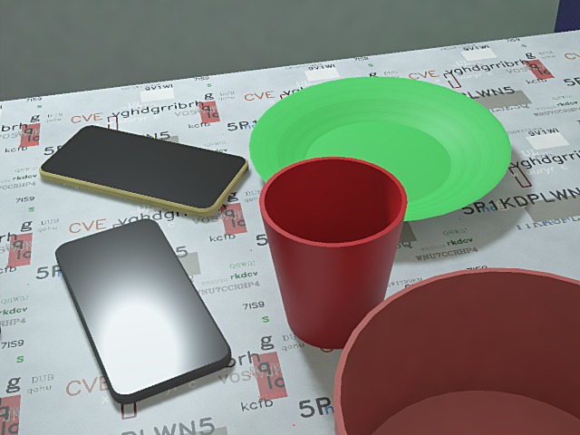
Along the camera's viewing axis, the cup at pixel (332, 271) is 0.466 metres out.
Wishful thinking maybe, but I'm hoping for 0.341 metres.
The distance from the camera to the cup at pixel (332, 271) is 0.466 metres.
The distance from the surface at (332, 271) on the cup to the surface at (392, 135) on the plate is 0.26 metres.
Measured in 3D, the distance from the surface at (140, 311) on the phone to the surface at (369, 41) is 0.618 metres.
